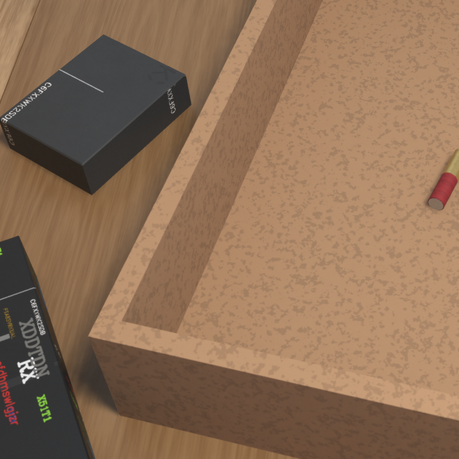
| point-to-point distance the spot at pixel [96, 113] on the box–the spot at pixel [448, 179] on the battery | 8.6 in |
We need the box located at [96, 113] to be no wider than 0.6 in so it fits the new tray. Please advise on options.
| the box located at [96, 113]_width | 3.9 in |
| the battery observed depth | 23.4 in |
